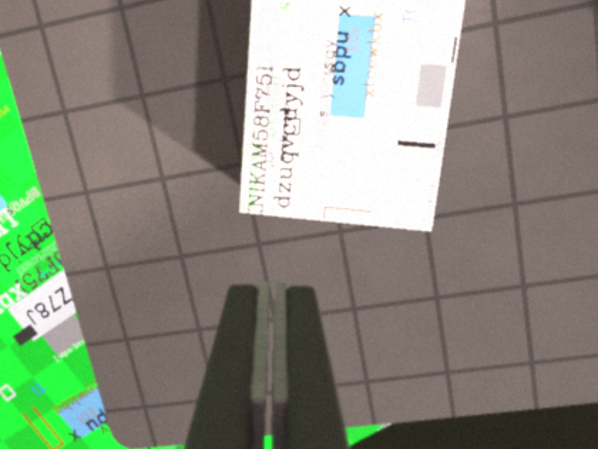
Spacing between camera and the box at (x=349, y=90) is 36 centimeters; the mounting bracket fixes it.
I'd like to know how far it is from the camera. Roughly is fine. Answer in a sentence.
It's 36 centimeters away.
